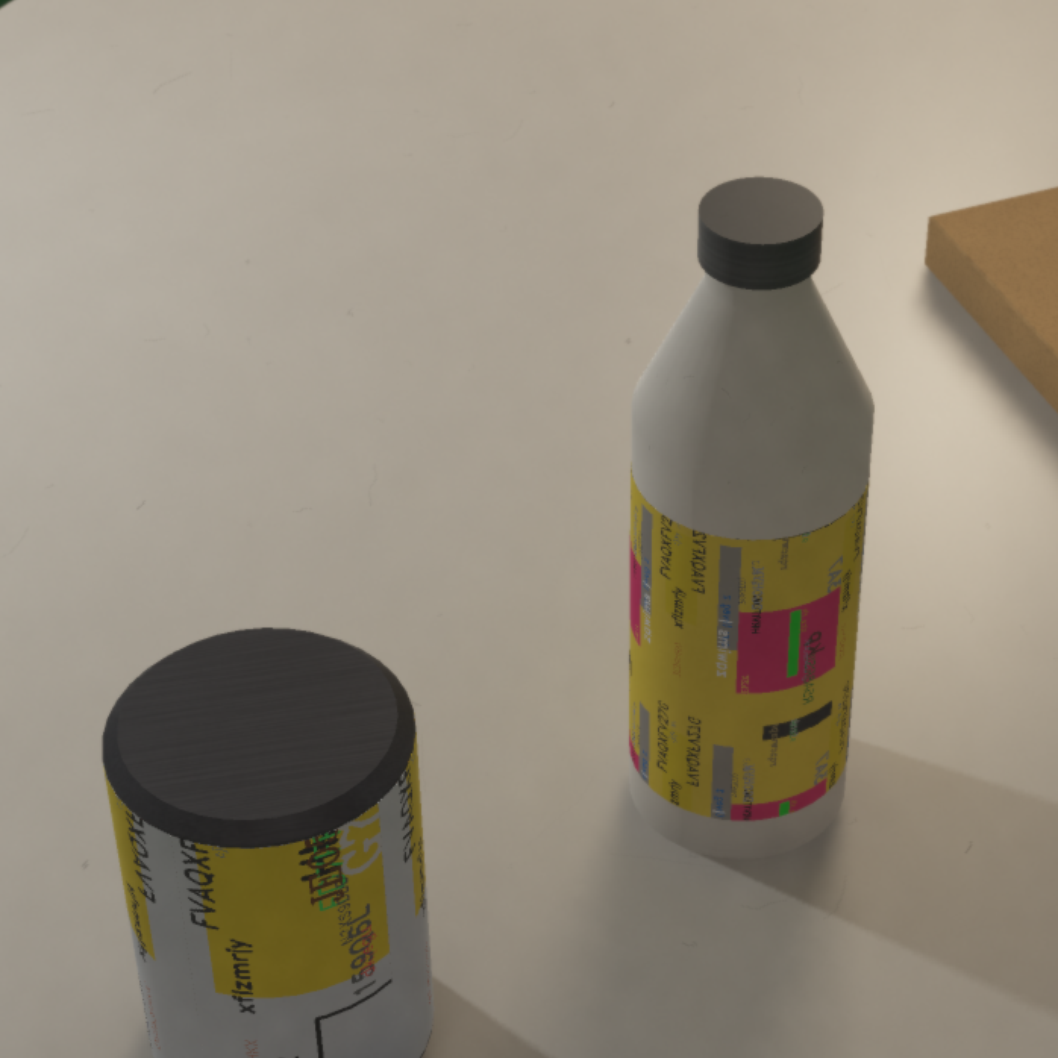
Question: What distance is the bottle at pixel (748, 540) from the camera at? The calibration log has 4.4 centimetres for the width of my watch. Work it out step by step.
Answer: True size ≈ 6.0 cm
Edge pixels: (631, 517), (866, 519)
Apparent size = √((866 - 631)² + (519 - 517)²) = 235 px
Focal length ≈ 2710 px
Depth = focal length × true size / apparent size = 2710 × 6.0 / 235 = 69.2 cm
